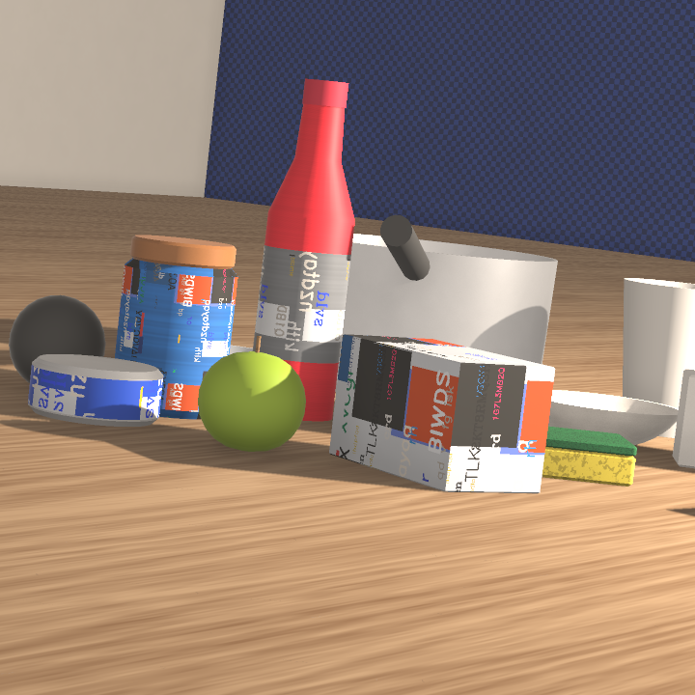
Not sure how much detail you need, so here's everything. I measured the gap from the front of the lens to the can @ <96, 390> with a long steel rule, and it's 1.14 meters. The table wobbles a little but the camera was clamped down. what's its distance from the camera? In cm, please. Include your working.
Depth = 114.0 cm (your figure)
There's nothing to calculate: the depth is 114.0 cm.
